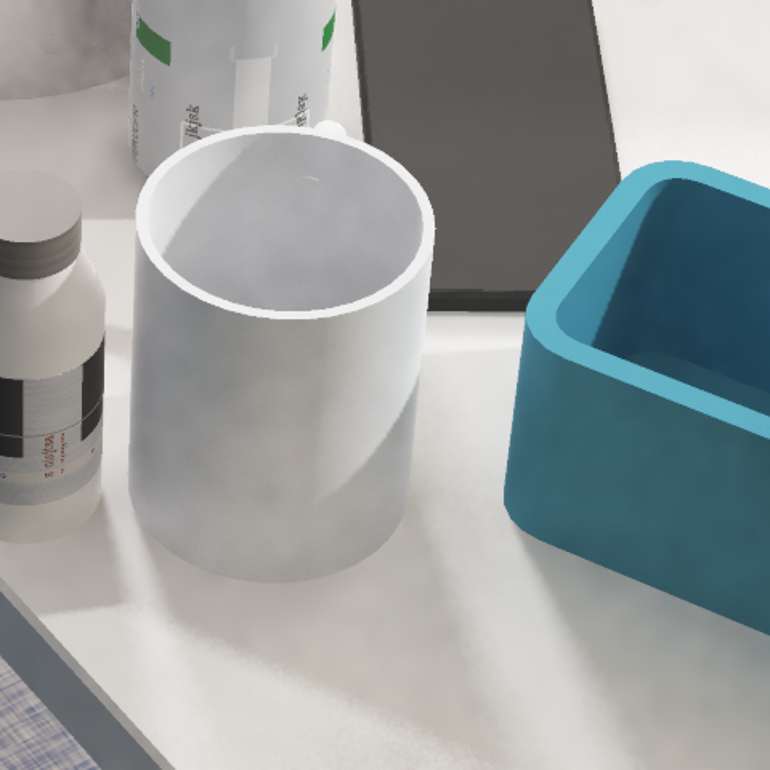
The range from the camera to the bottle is 1.008 m.
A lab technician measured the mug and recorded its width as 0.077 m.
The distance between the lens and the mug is 0.989 m.
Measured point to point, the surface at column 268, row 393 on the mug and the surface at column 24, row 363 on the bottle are 0.065 m apart.
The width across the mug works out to 0.077 m.
